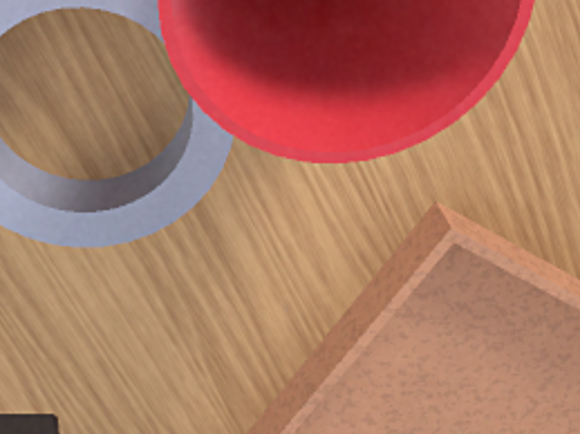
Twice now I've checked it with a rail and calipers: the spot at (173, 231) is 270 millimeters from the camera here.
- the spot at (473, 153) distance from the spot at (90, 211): 116 millimeters
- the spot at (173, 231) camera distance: 270 millimeters
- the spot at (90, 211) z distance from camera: 241 millimeters
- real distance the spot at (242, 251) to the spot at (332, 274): 30 millimeters
